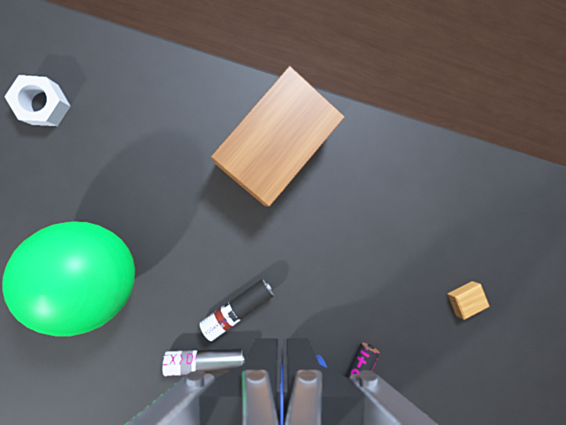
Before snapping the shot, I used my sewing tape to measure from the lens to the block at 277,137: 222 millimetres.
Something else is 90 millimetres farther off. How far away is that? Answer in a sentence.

It works out to 312 millimetres.

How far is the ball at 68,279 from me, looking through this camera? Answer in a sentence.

That's 184 millimetres.

